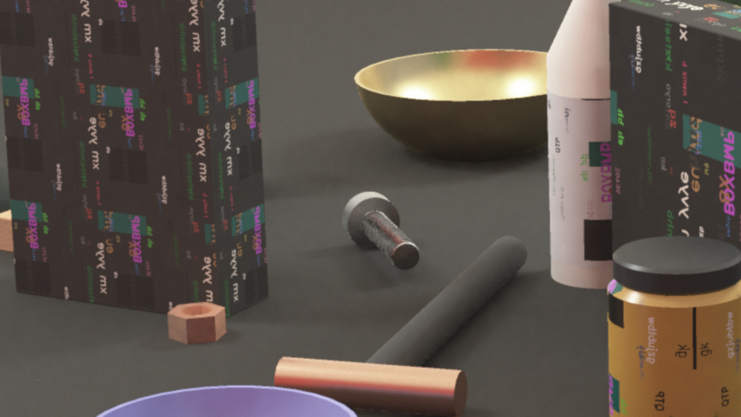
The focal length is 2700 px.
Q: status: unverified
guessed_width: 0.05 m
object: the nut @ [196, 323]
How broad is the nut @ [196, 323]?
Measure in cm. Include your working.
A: Depth ≈ 171.5 cm
Edge pixels: (168, 325), (225, 320)
Size in the image = √((225 - 168)² + (325 - 320)²) = 57 px
Actual size = depth · size in the image / focal length = 171.5 · 57 / 2700 = 3.6 cm
